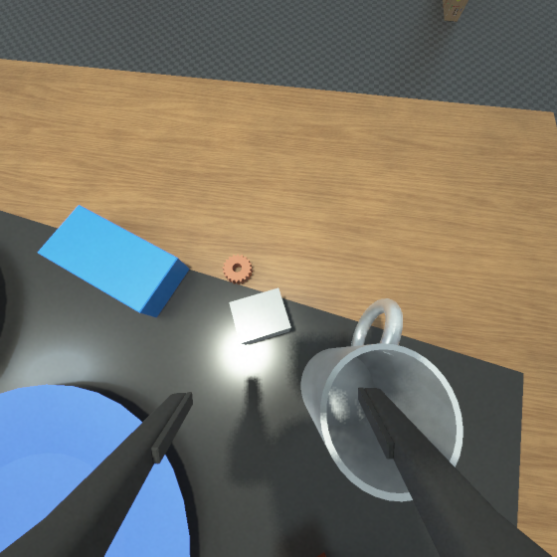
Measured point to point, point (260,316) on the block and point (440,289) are 184 millimetres apart.
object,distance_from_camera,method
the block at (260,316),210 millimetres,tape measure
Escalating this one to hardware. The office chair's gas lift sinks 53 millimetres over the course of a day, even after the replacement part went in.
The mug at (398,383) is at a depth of 180 millimetres.
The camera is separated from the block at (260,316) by 210 millimetres.
